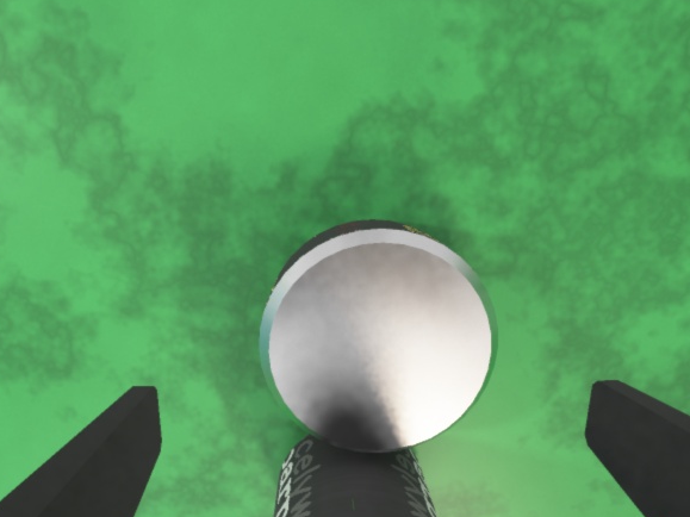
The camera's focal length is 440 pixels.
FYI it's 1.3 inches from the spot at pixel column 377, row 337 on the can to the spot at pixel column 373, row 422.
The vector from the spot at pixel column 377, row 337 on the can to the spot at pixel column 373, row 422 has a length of 1.3 inches.
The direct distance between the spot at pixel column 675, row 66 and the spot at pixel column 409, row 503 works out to 7.5 inches.
